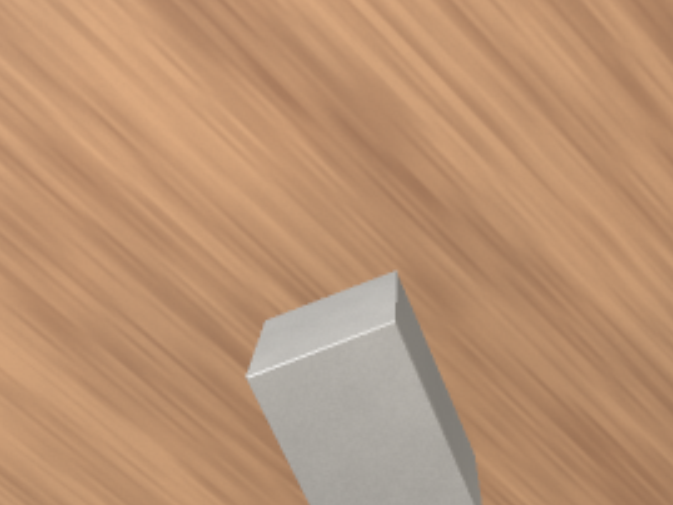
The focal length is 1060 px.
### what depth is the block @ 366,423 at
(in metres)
0.223

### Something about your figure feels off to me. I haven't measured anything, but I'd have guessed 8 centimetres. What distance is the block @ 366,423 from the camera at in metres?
0.223

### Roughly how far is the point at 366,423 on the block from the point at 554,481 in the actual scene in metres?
0.067

